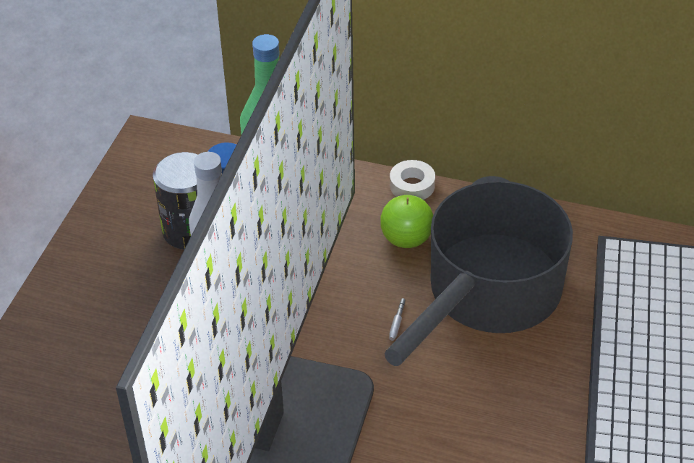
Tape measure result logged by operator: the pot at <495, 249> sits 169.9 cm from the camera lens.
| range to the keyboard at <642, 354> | 156.1 cm |
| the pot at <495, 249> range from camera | 169.9 cm |
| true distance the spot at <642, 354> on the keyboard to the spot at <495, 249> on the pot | 24.1 cm |
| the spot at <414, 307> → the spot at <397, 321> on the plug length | 3.9 cm |
